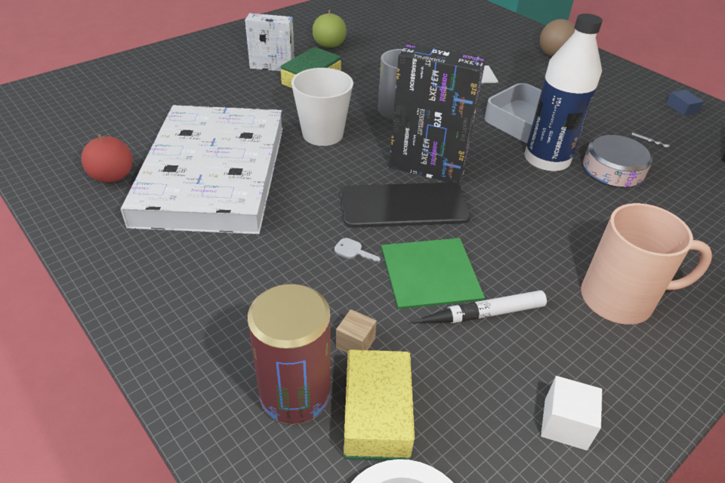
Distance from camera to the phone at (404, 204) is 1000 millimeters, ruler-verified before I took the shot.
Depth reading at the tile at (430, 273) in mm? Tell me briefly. The tile at (430, 273) sits 893 millimeters from the camera.
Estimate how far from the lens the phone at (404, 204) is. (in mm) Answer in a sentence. Relative to the camera, the phone at (404, 204) sits at a depth of 1000 millimeters.
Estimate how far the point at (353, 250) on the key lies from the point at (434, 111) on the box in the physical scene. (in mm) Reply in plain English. Straight-line distance, the point at (434, 111) on the box to the point at (353, 250) on the key: 274 millimeters.
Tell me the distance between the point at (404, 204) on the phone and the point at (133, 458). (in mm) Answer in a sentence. A straight line from the point at (404, 204) on the phone to the point at (133, 458) would be 1055 millimeters long.
